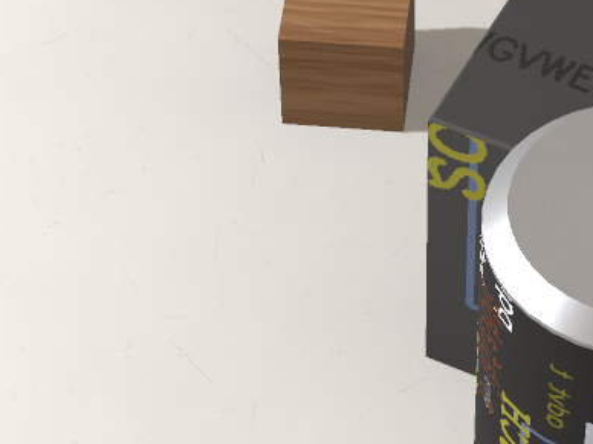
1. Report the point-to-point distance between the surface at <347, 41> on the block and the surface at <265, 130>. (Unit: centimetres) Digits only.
3.4
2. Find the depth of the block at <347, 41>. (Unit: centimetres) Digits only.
61.7
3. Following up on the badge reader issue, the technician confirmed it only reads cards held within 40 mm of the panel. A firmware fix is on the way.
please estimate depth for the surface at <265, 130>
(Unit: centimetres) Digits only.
63.8
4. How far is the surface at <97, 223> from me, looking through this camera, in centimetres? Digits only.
62.2
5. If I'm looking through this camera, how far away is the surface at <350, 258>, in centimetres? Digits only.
61.3
